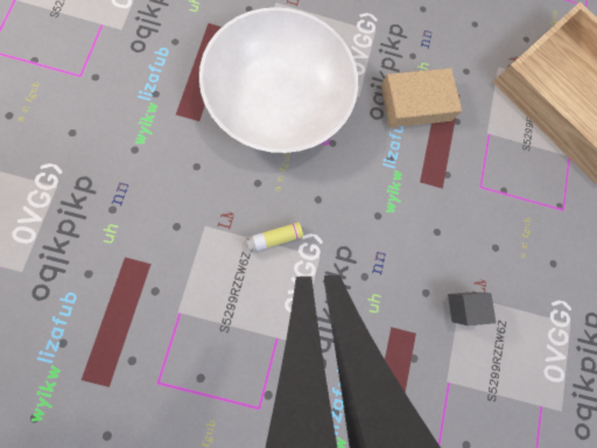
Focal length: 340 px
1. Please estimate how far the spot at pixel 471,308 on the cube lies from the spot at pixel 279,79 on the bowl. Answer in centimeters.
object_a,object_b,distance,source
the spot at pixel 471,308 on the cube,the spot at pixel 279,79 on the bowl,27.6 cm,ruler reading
27.6
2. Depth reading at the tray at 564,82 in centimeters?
35.9
